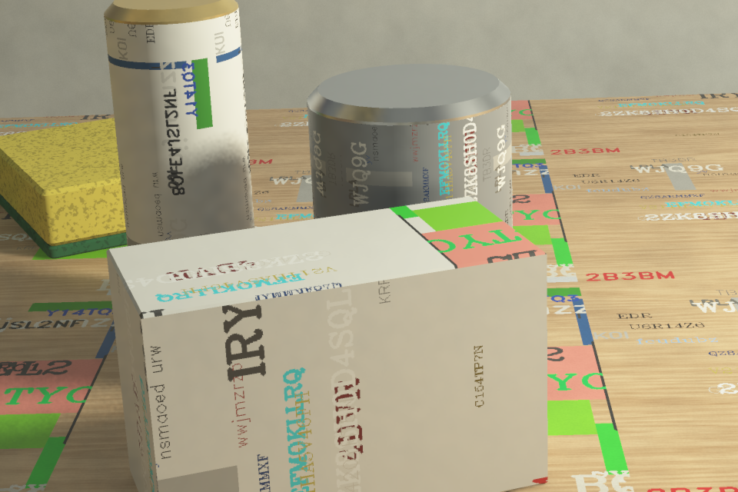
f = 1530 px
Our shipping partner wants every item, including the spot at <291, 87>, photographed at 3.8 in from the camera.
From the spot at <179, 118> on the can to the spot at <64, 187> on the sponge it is 5.5 in.
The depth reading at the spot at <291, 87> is 46.1 in.
